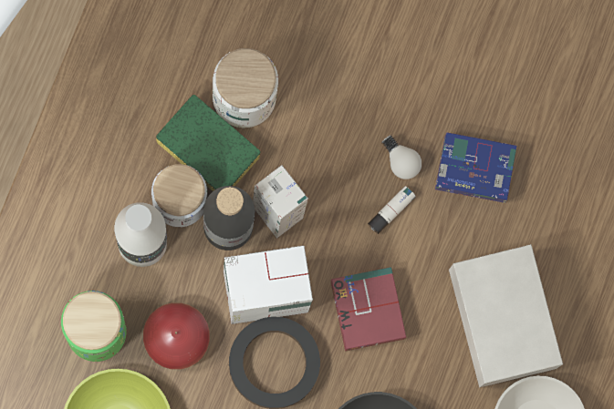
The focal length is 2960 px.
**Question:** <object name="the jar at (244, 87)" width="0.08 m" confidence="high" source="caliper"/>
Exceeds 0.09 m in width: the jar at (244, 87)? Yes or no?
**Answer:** No.

